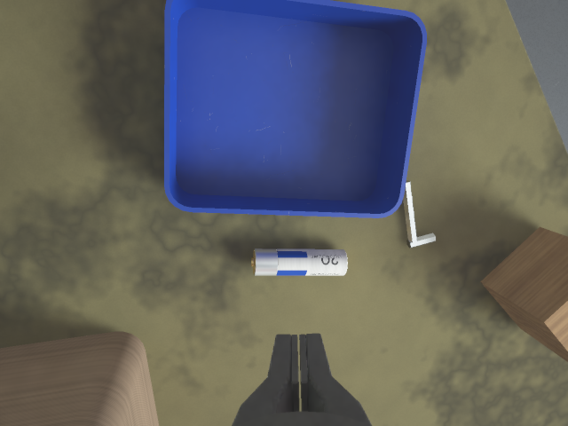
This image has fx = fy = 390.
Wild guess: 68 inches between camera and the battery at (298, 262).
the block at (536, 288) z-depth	8 inches
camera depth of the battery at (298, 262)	8 inches
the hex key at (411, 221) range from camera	9 inches
